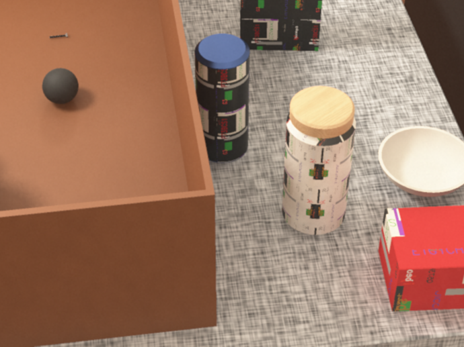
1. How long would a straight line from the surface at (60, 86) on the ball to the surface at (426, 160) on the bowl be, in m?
0.39 m
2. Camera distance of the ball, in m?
1.06 m
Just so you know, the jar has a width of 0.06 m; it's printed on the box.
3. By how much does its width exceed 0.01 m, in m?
0.05 m
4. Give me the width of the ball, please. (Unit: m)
0.04 m
